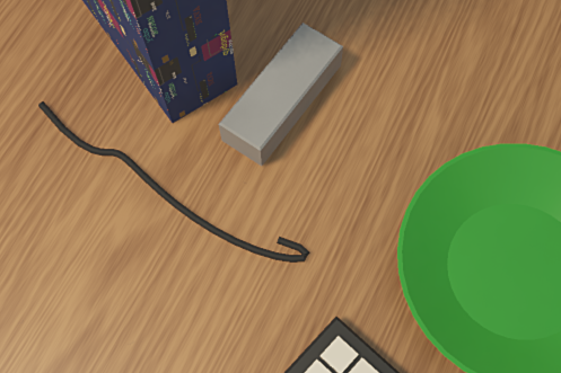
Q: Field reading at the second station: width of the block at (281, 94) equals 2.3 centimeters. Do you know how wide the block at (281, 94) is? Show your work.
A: True size = 2.3 cm (your figure)
No estimate is needed, so the answer is 2.3 cm.
